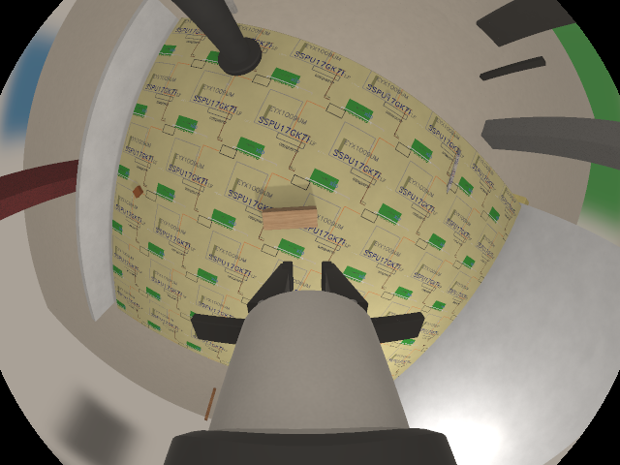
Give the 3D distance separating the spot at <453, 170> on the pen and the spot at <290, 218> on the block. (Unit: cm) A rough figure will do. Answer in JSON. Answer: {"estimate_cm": 39}
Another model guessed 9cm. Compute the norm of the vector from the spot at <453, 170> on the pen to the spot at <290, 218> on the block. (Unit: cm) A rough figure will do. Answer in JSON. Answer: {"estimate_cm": 39}
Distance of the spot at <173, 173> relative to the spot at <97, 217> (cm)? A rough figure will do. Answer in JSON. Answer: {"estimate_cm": 30}
